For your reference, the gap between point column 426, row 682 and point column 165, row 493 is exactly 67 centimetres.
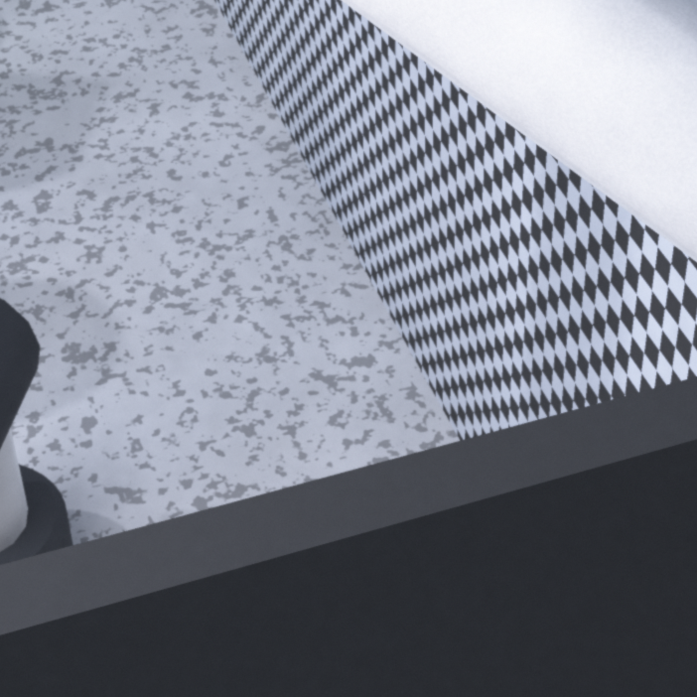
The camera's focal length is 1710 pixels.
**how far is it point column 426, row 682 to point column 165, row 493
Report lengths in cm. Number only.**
67

